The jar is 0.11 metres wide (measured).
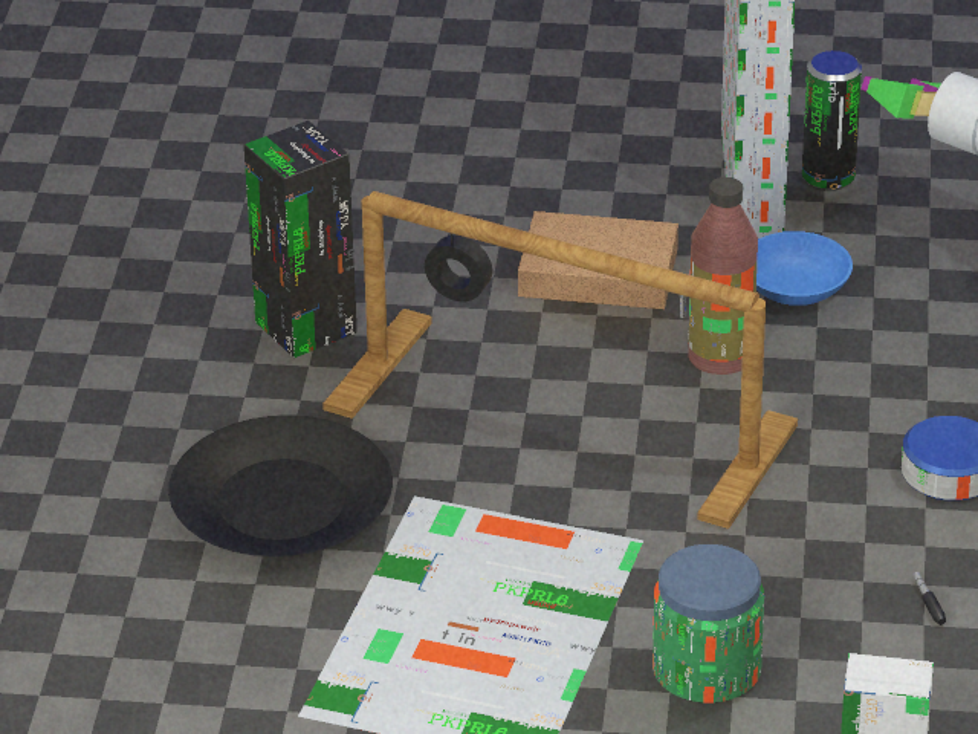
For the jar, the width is 0.11 metres.
